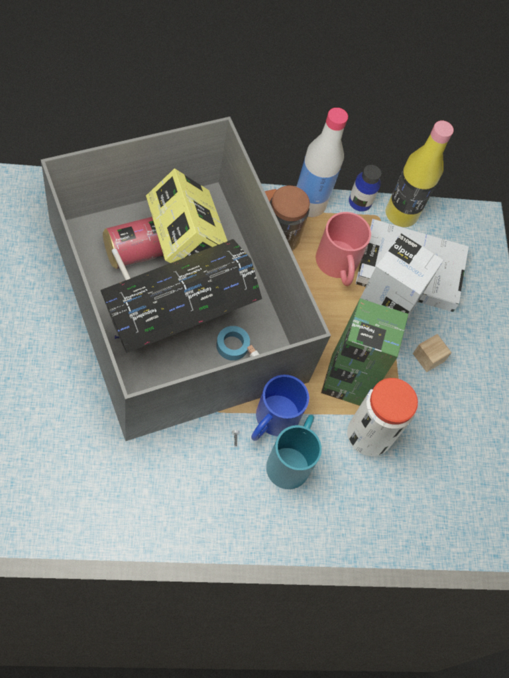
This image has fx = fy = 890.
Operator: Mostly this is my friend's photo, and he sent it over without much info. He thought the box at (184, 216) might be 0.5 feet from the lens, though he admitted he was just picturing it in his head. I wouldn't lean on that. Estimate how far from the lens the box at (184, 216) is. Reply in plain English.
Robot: I'd say 4.3 feet.
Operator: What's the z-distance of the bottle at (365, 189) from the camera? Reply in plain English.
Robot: Estimated at 4.9 feet.
